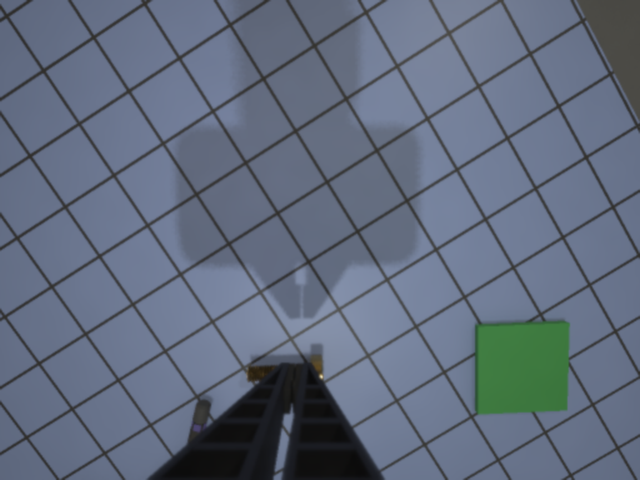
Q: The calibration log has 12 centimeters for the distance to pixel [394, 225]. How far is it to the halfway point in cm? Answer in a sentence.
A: That comes to 6 centimetres.
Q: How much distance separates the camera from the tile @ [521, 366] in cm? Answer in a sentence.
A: The depth is 12.2 centimetres.
